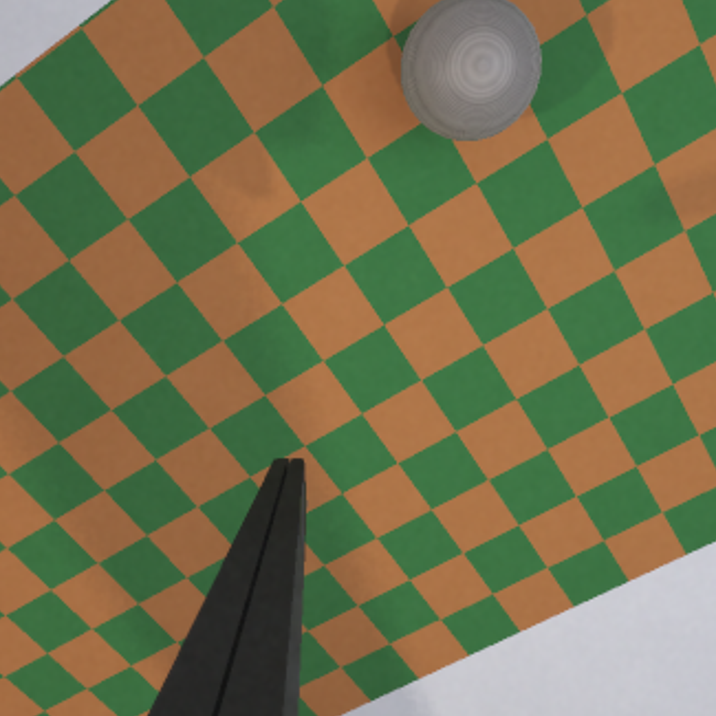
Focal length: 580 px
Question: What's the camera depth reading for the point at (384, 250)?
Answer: 8.3 in

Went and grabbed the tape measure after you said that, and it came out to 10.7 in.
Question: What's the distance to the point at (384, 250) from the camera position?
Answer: 10.7 in

